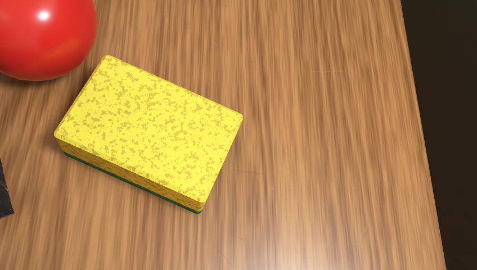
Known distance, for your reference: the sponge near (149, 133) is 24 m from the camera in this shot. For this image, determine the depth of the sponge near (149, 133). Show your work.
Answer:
24 m can't be right, so I'll go by the picture.
Actual size ≈ 8.6 cm
Endpoints: (75, 99), (222, 165)
Apparent size = √((222 − 75)² + (165 − 99)²) = 161 px
Focal length ≈ 450 px
Distance = focal length × actual size / apparent size = 450 × 8.6 / 161 = 24.0 cm
